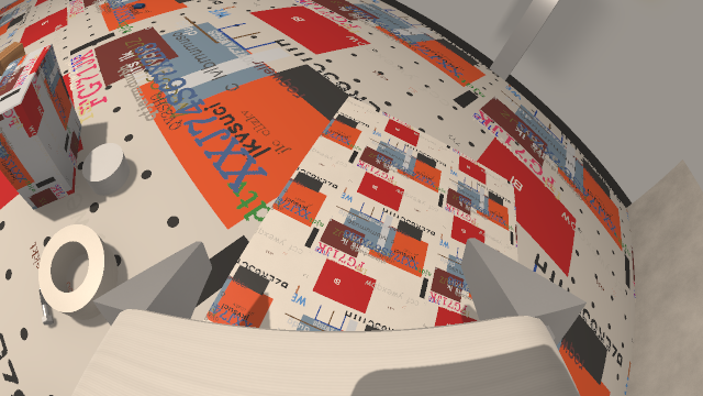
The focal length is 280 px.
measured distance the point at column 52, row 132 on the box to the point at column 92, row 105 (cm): 10
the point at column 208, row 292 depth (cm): 14.1
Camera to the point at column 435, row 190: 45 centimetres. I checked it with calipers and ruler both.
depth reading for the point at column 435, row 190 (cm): 45
